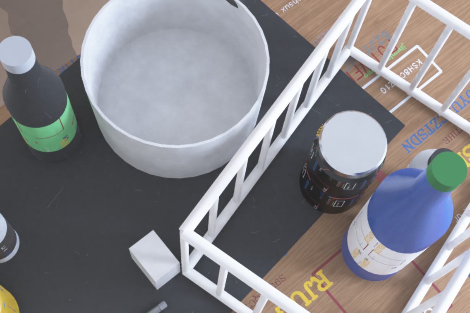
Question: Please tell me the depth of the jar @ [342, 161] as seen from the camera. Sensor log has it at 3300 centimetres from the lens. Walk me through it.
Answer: 3300 centimetres can't be right, so I'll go by the picture.
Physical size ≈ 7.2 cm
Endpoints: (311, 146), (374, 178)
Size in the image = √((374 − 311)² + (178 − 146)²) = 71 px
Focal length ≈ 830 px
Depth = focal length × physical size ÷ size in the image = 830 × 7.2 ÷ 71 = 84.2 cm
